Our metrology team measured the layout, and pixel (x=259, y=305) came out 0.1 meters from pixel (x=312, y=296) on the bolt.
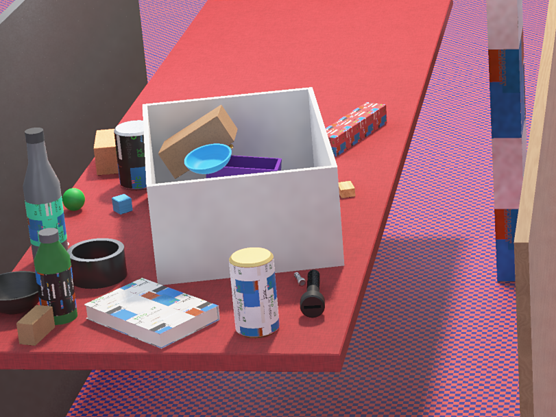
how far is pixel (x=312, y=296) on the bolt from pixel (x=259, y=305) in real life 0.1 meters
